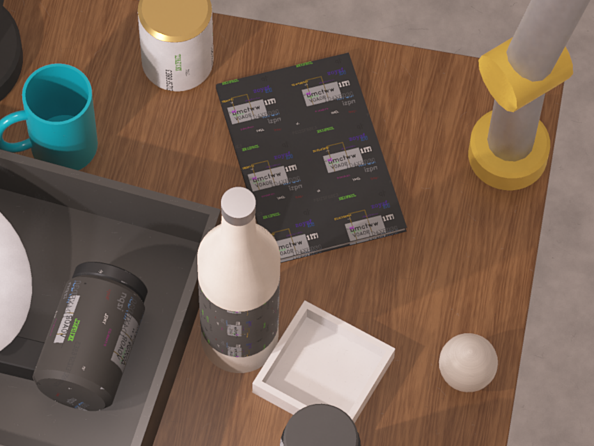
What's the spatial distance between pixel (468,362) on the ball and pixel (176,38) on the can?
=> Approximately 0.43 meters
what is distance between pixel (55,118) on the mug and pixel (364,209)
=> Approximately 0.33 meters
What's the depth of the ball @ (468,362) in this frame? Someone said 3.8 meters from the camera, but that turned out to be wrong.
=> Approximately 2.38 meters
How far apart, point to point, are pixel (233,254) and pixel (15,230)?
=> Approximately 0.34 meters
